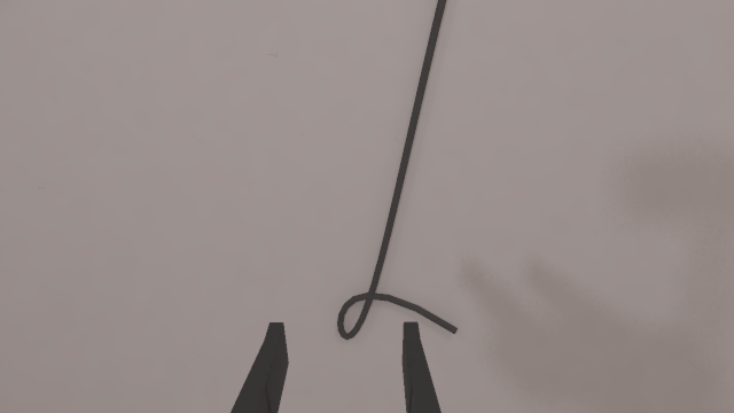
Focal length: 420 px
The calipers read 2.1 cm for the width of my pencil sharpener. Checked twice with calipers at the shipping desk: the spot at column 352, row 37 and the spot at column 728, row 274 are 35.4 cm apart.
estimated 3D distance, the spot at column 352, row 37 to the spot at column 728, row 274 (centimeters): 35.4
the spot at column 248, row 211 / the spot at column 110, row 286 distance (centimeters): 22.8
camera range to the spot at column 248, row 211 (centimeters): 43.2
